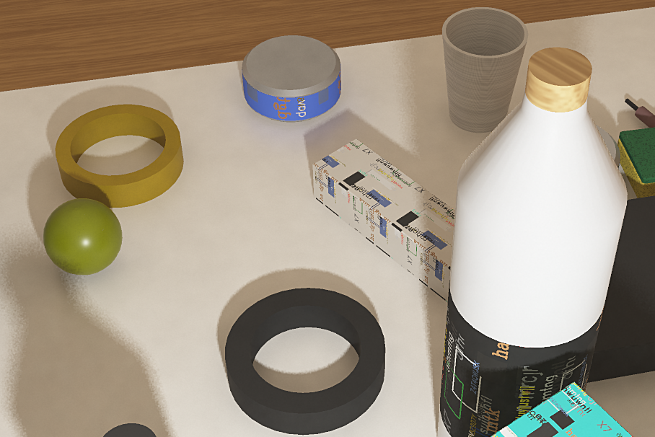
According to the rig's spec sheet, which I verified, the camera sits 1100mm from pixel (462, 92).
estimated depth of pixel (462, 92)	1100mm.
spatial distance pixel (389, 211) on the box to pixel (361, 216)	33mm.
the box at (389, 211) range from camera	999mm.
